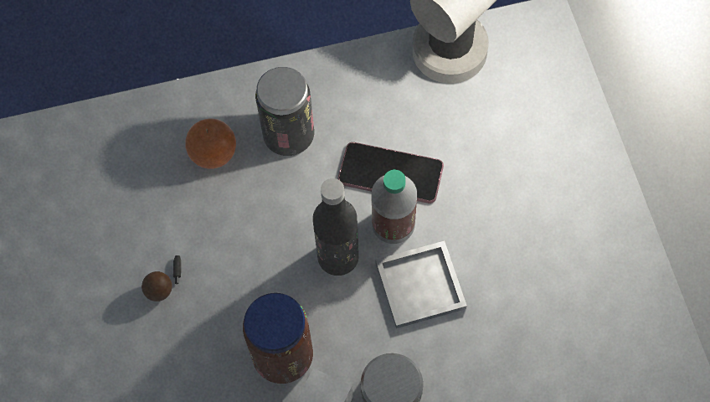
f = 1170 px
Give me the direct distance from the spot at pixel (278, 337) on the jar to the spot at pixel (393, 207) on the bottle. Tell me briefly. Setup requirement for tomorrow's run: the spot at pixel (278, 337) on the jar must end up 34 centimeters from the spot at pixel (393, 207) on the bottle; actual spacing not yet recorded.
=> roughly 25 centimeters
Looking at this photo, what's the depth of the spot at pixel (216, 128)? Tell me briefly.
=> 171 centimeters from the camera.
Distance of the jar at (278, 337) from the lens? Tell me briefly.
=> Maybe 149 centimeters.
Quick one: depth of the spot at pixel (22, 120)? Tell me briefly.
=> About 180 centimeters from the camera.
